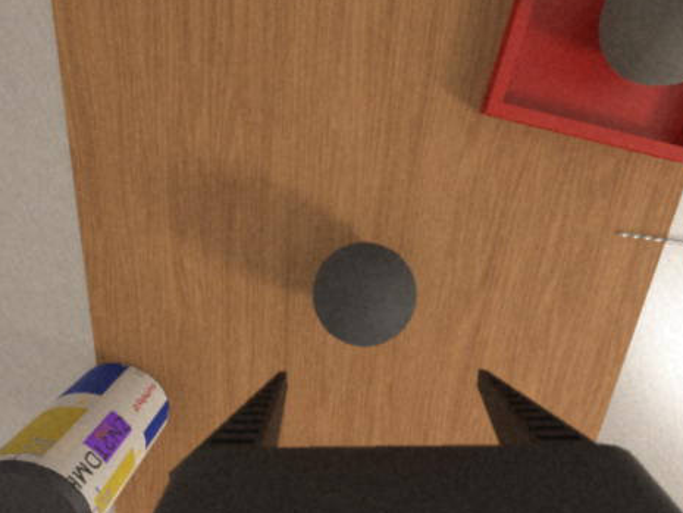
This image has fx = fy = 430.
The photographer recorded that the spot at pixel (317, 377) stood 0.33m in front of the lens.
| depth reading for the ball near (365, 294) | 0.238m |
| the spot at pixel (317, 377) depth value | 0.33m |
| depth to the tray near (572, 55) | 0.253m |
